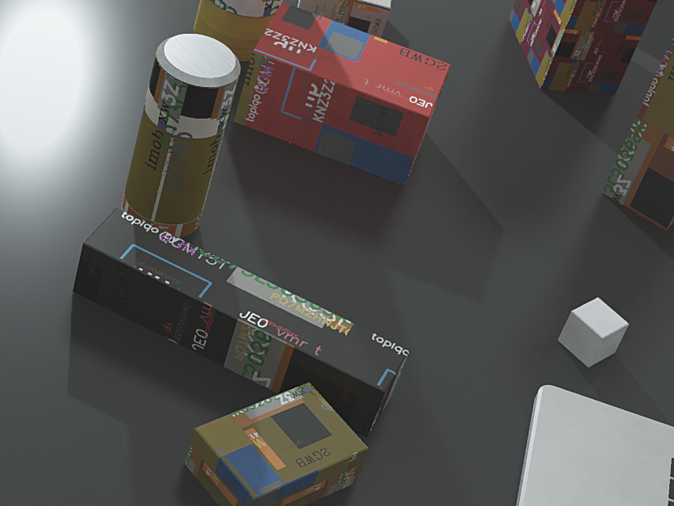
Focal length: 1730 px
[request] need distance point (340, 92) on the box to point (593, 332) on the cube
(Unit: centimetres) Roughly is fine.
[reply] 25 cm
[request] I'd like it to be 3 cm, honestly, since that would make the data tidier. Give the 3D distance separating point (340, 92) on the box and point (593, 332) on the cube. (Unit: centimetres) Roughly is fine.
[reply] 25 cm
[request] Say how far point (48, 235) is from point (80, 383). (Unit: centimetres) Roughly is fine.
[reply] 13 cm
